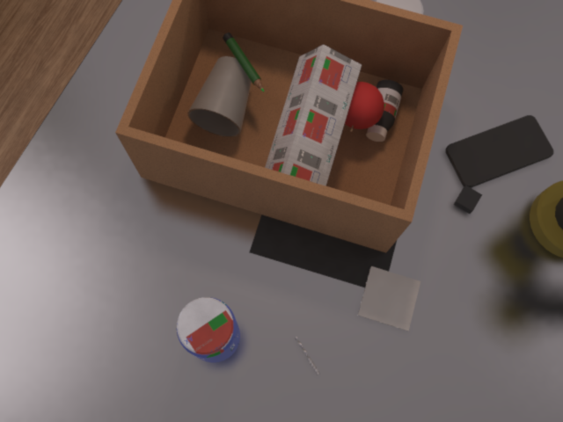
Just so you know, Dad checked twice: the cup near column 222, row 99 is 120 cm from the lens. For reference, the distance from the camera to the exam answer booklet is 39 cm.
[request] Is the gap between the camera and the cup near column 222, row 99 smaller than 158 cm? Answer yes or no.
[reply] yes
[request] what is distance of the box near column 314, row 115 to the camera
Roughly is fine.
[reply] The camera is 112 cm from the box near column 314, row 115.
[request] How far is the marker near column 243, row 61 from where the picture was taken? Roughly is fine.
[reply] That's 122 cm.
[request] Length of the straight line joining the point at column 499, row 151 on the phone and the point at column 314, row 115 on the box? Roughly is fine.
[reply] Straight line: 44 cm.
